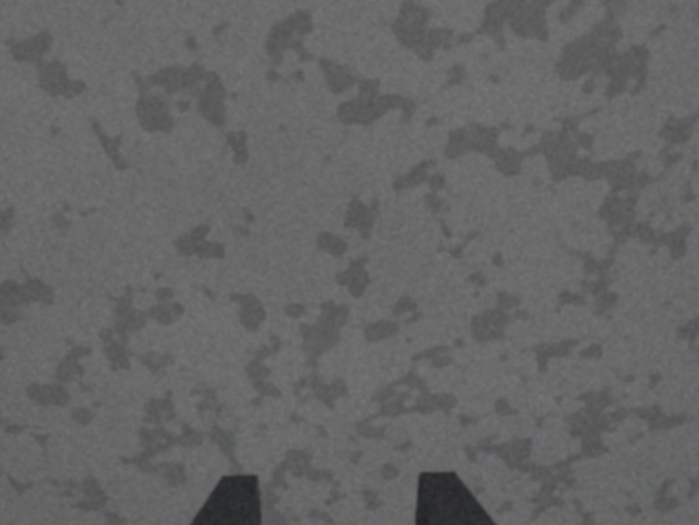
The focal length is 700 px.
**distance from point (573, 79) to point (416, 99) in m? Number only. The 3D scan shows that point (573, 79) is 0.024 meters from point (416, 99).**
0.024

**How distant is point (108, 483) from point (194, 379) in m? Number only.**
0.035

